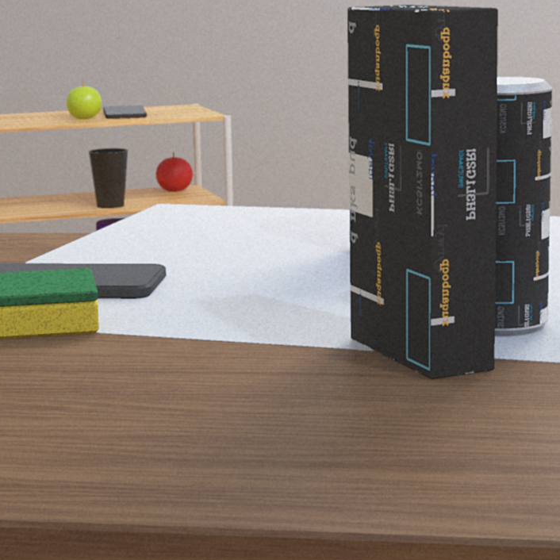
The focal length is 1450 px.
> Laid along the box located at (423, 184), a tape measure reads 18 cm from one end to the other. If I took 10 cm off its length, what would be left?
8 cm
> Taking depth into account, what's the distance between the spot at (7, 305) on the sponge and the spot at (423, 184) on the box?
25.1 cm
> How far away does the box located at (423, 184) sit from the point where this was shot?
70.1 cm
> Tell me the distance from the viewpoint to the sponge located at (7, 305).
80.9 cm
